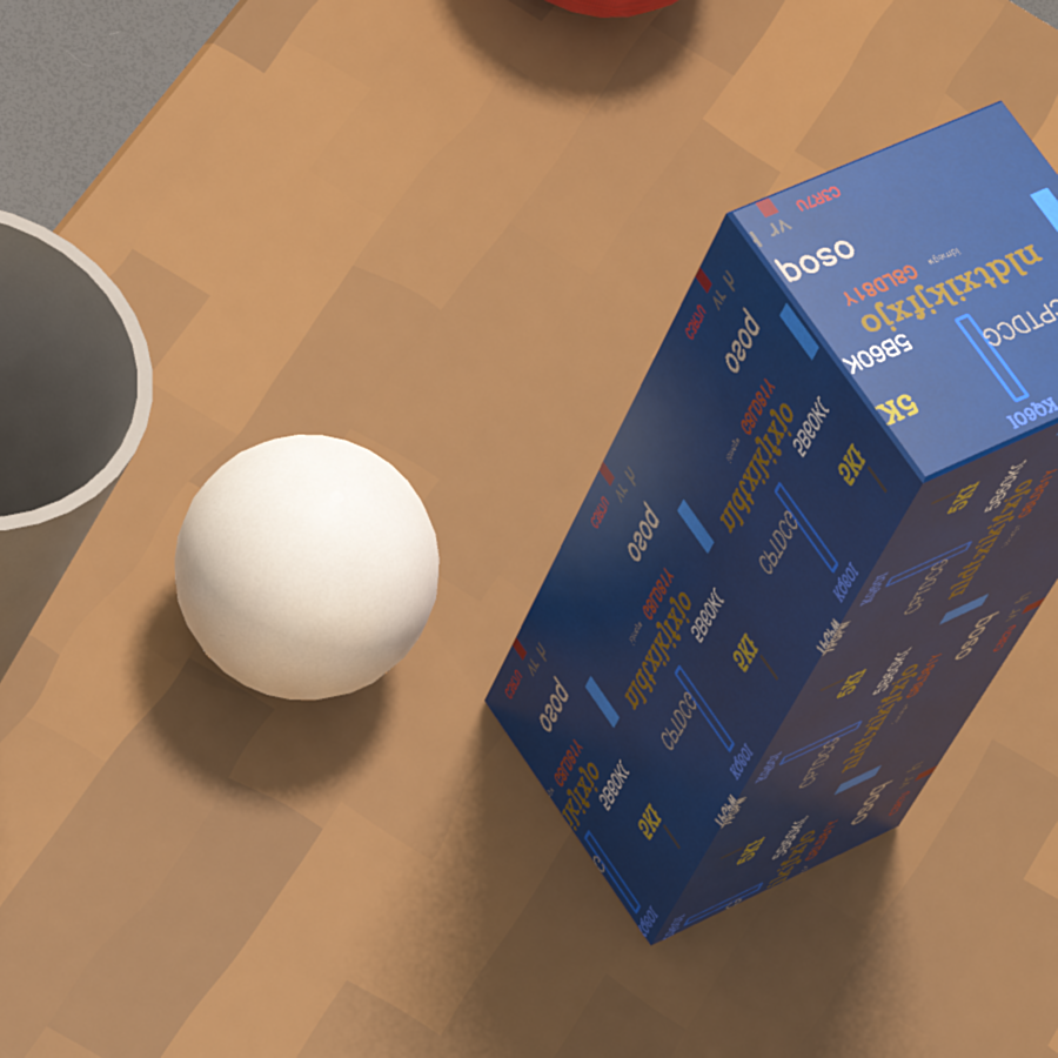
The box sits 42 in from the camera.
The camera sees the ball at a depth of 45 in.
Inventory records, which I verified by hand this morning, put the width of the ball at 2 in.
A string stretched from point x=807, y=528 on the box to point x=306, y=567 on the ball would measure 5 in.
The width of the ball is 2 in.
